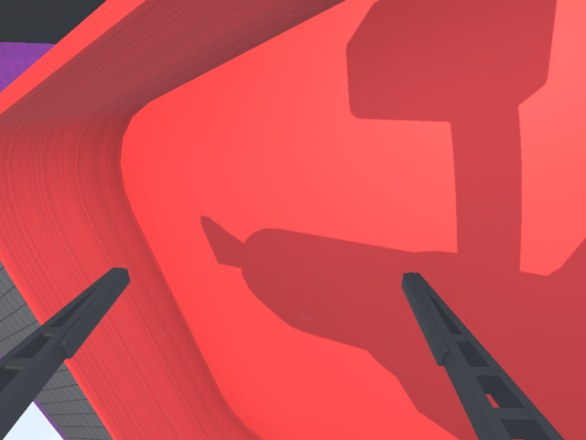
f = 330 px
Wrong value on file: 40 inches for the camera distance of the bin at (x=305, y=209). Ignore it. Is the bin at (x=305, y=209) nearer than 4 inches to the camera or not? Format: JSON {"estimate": false}
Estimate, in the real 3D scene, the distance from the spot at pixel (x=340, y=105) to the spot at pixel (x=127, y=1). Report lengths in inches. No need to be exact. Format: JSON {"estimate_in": 3}
